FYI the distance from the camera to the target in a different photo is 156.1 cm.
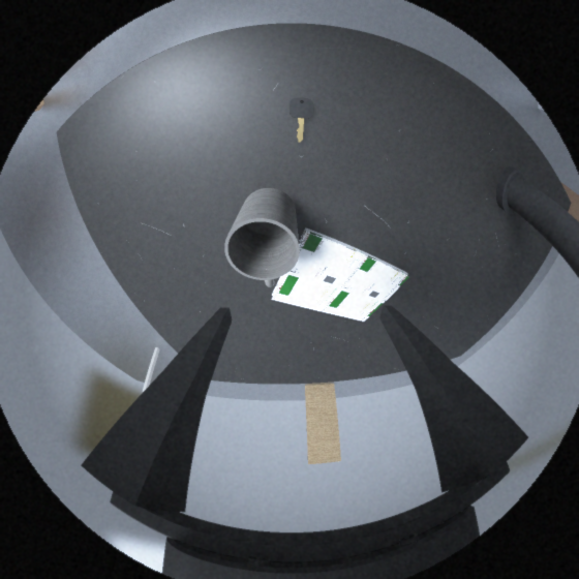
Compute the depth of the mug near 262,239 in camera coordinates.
24.4 cm
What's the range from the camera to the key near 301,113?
14.2 cm
